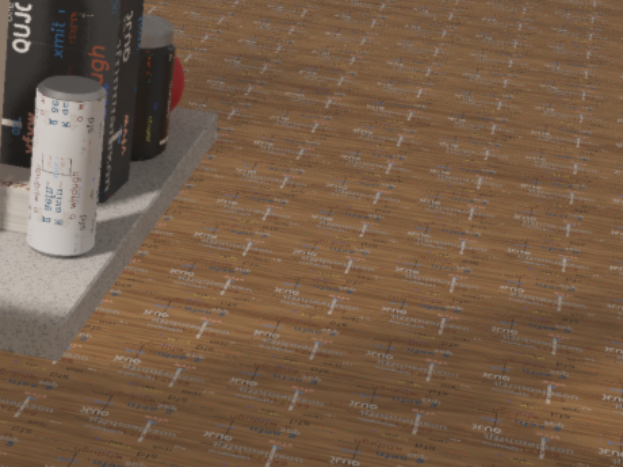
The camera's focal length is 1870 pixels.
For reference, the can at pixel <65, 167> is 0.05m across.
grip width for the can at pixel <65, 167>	0.05m
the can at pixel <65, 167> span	0.14m
